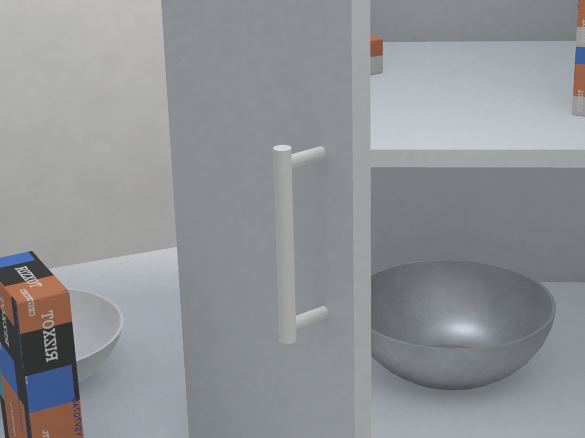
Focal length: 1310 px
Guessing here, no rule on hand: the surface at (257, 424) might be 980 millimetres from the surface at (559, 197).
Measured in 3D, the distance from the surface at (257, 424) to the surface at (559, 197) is 464 millimetres.
